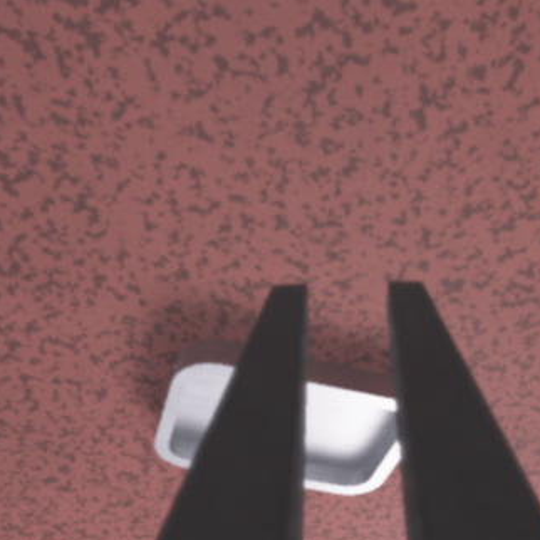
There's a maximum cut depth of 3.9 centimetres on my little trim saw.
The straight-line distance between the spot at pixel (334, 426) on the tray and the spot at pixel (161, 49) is 15.6 centimetres.
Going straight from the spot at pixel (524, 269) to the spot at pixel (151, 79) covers 12.5 centimetres.
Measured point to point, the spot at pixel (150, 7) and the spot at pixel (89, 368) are 13.4 centimetres apart.
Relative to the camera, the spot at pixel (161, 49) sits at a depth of 14.1 centimetres.
